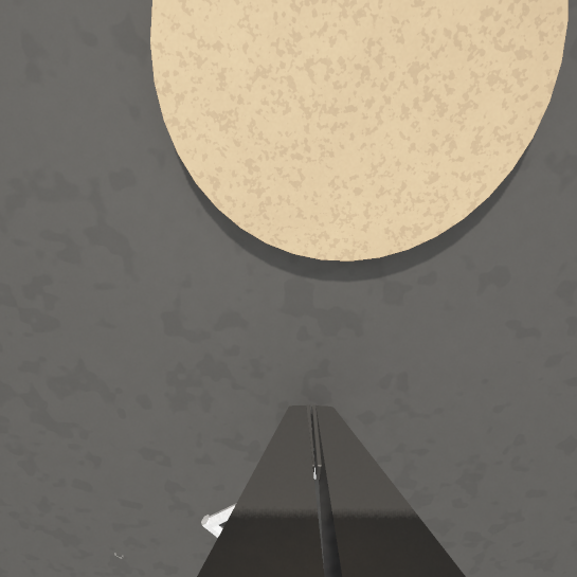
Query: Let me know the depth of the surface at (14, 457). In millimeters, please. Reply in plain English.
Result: Seen from the camera, the surface at (14, 457) lies at a depth of 138 millimetres.
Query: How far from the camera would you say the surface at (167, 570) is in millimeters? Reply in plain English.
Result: The depth of the surface at (167, 570) is 168 millimetres.
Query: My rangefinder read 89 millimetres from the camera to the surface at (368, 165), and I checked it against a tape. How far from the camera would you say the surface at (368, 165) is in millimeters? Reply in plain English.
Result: The camera is separated from the surface at (368, 165) by 89 millimetres.
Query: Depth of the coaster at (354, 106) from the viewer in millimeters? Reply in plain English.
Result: The camera is separated from the coaster at (354, 106) by 84 millimetres.
